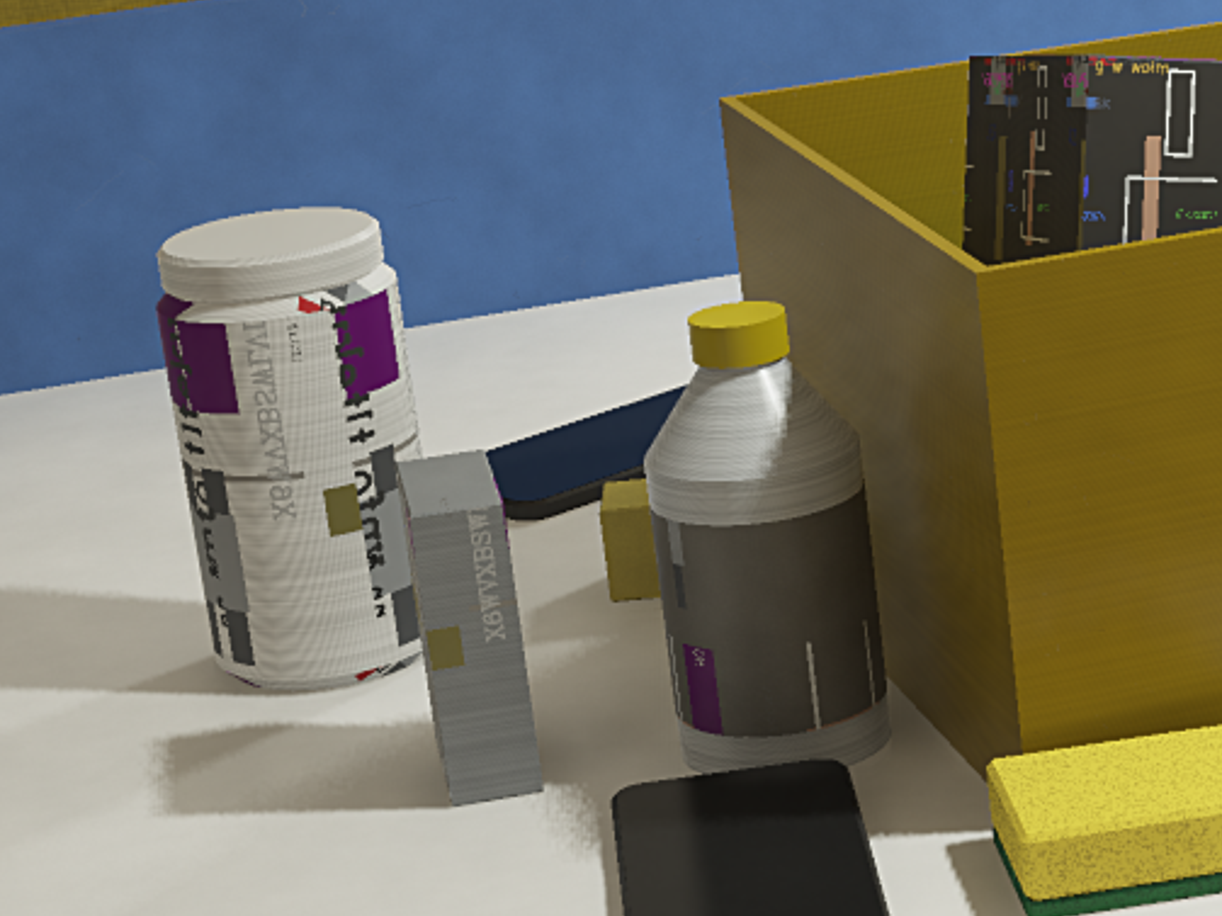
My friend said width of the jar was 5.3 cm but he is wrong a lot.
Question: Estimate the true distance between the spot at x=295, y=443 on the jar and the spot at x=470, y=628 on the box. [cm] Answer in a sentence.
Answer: My estimate is 13.6 cm.

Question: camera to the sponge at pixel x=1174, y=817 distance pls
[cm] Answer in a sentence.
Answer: The sponge at pixel x=1174, y=817 sits about 105.2 cm away.

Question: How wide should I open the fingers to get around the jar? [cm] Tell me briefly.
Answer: About 7.9 cm across.

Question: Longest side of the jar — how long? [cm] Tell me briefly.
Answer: Around 16.3 cm, longest side.

